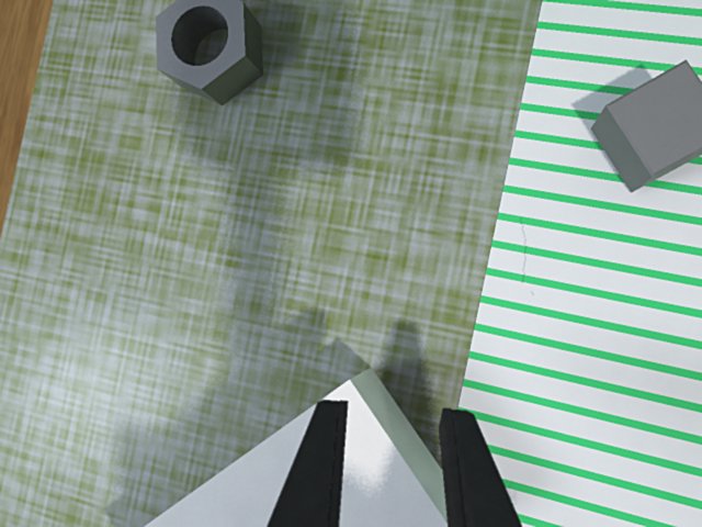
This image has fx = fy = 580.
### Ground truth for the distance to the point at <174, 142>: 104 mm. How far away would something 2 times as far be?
208 mm

